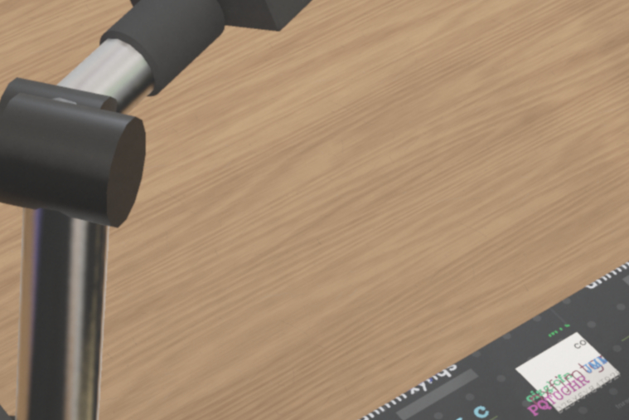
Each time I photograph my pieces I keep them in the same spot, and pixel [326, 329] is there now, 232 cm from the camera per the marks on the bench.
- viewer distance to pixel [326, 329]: 232 cm
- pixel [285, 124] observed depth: 253 cm
